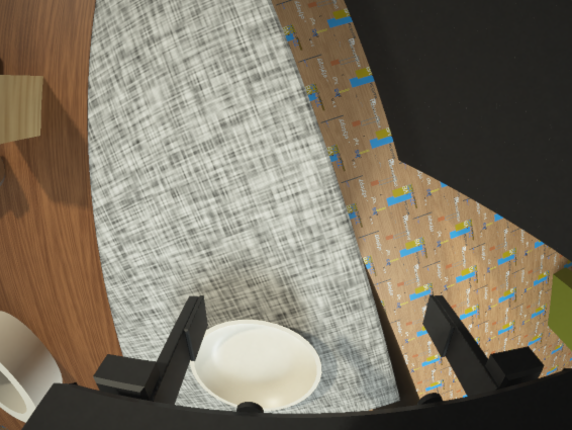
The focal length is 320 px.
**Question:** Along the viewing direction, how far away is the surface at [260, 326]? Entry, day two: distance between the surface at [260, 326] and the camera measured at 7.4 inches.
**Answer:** 7.4 inches.

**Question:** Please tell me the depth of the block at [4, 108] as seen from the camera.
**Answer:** 4.8 inches.

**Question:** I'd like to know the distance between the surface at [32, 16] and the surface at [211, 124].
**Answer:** 6 inches.

